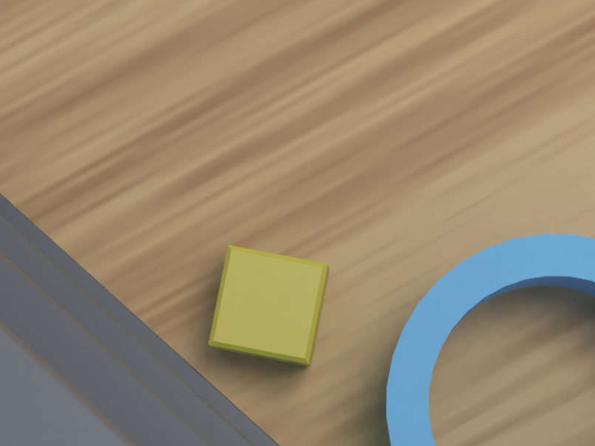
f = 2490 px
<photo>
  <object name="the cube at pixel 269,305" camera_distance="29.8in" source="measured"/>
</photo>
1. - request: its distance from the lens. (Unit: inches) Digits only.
29.8
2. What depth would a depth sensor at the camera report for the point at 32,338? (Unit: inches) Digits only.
18.8
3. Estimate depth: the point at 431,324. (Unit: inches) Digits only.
29.1
